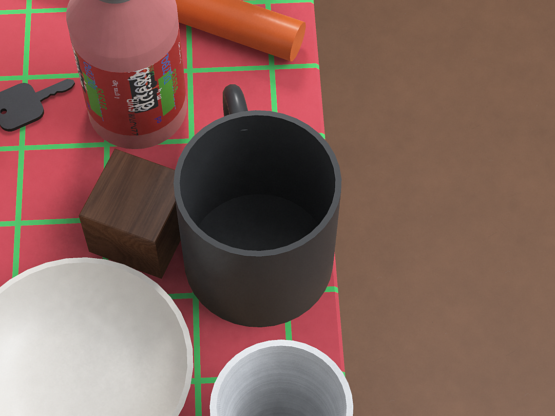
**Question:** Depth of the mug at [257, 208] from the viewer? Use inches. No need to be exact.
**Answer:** 27

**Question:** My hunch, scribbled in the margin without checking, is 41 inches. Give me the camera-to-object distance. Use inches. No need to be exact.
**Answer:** 27

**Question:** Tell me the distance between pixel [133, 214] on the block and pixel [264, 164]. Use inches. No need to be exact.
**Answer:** 3

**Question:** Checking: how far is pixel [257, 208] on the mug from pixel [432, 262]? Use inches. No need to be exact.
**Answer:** 42

